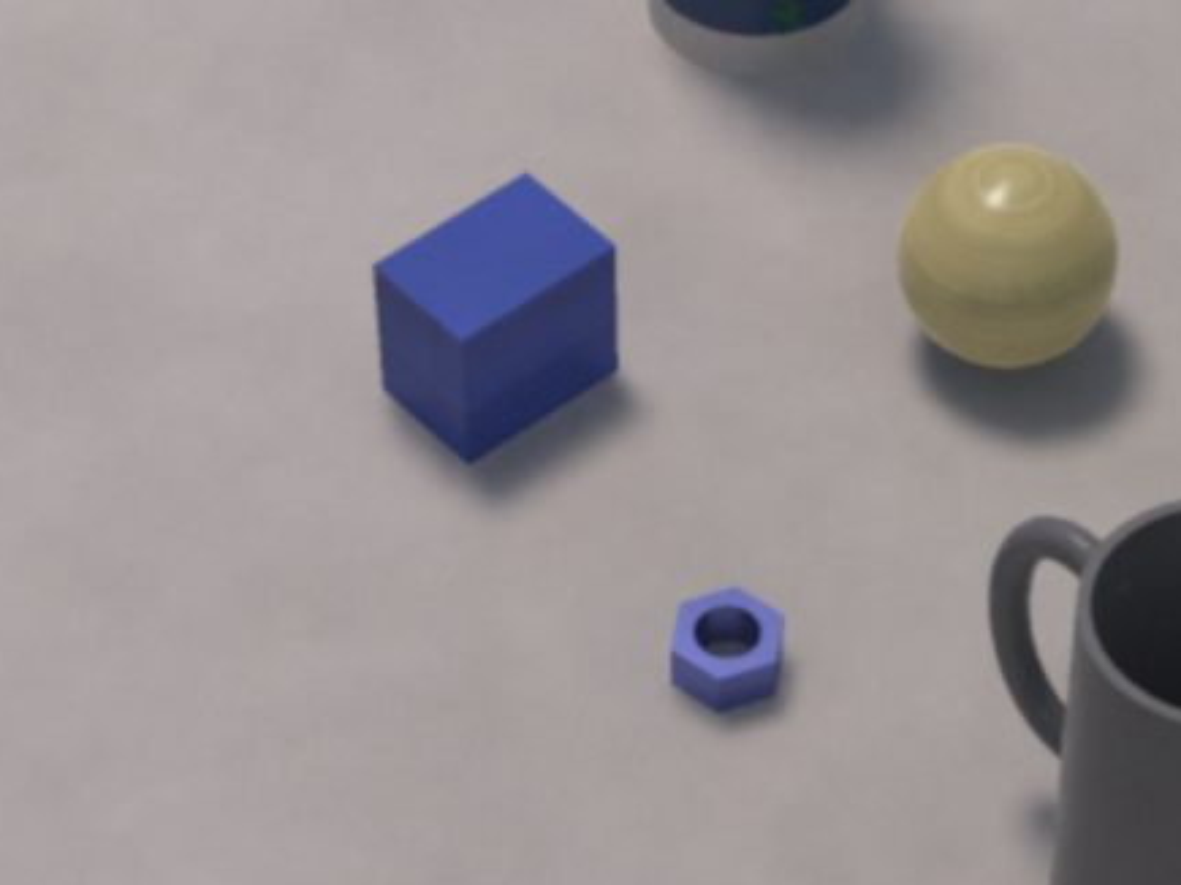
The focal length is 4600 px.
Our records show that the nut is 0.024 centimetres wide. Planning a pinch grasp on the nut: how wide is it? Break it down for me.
0.024 centimetres can't be right, so I'll go by the picture.
Distance from the camera ≈ 110.8 cm
Opposite edges: (671, 650), (783, 650)
Span in pixels = 783 − 671 = 112 px
Real span = distance from the camera × span in pixels / focal length = 110.8 × 112 / 4600 = 2.7 cm
